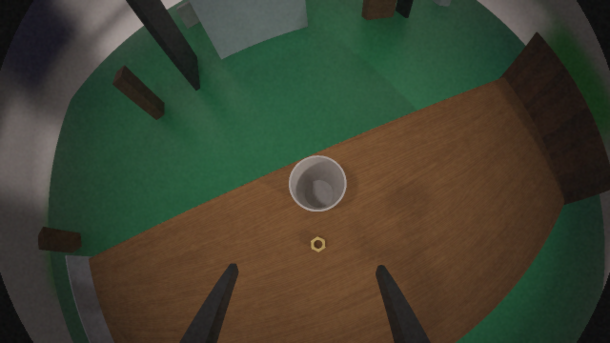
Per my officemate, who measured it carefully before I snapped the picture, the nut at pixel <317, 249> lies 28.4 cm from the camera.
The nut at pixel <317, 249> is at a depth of 28.4 cm.
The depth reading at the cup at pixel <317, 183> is 32.1 cm.
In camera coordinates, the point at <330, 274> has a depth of 28 cm.
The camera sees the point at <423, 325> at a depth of 23.1 cm.
